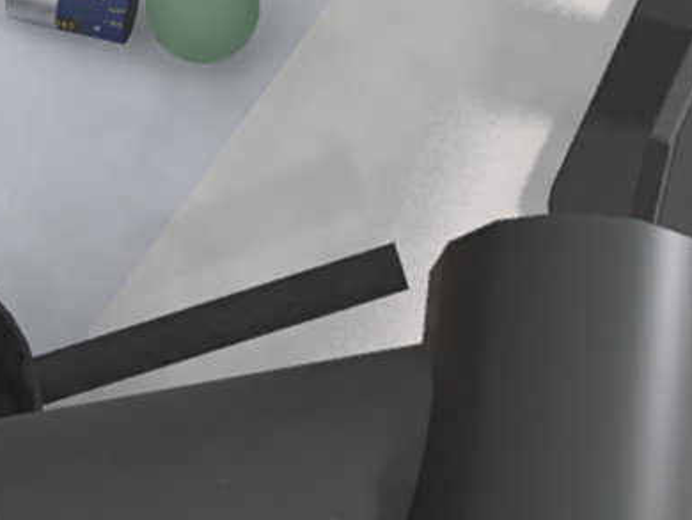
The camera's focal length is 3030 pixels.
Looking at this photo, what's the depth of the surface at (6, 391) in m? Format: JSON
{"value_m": 1.418}
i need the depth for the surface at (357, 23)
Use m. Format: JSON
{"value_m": 1.525}
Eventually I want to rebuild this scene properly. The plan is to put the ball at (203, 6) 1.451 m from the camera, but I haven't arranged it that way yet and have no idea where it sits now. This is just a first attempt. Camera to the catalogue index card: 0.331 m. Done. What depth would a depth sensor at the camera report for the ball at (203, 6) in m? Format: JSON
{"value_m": 1.468}
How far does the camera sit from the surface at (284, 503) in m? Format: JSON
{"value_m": 0.692}
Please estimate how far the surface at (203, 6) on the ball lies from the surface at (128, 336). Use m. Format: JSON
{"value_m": 0.211}
